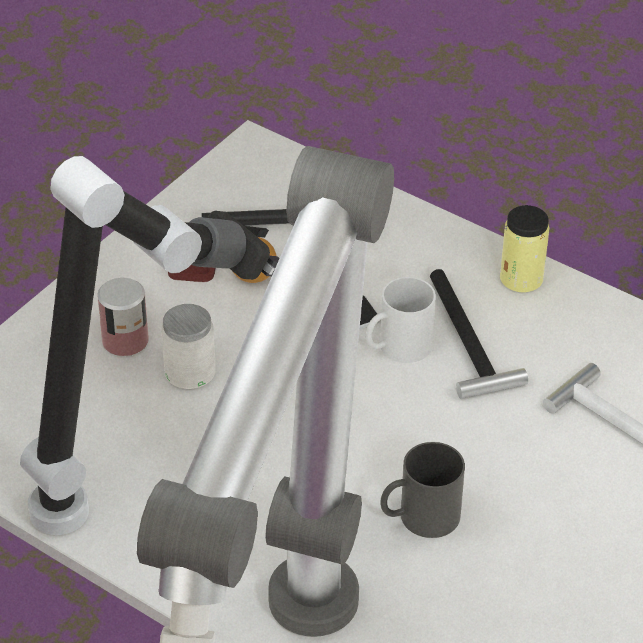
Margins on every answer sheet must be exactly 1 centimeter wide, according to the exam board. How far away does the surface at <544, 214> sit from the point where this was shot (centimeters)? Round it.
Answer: Roughly 305 centimeters from the viewpoint.
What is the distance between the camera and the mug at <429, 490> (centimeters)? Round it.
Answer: 267 centimeters from the camera.
